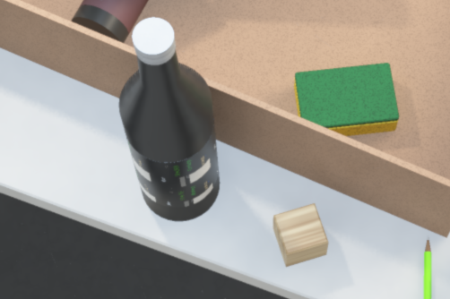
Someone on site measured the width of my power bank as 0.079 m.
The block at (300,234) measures 0.044 m across.
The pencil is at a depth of 1.064 m.
